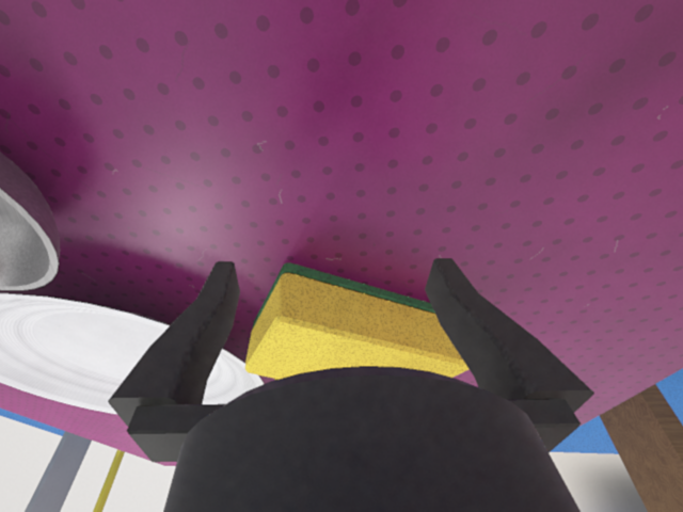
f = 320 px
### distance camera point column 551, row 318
In camera coordinates, point column 551, row 318 has a depth of 8.2 in.

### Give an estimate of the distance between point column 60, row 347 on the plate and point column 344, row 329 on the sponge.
The vector from point column 60, row 347 on the plate to point column 344, row 329 on the sponge has a length of 9.7 in.

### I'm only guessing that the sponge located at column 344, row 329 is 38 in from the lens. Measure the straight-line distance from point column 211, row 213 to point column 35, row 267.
A straight line from point column 211, row 213 to point column 35, row 267 would be 3.4 in long.

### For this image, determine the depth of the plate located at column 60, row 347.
The distance between the lens and the plate located at column 60, row 347 is 9.2 in.

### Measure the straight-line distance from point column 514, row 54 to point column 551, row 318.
From point column 514, row 54 to point column 551, row 318 it is 6.5 in.

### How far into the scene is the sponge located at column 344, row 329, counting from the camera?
Along the camera's viewing axis, the sponge located at column 344, row 329 is 6.1 in out.

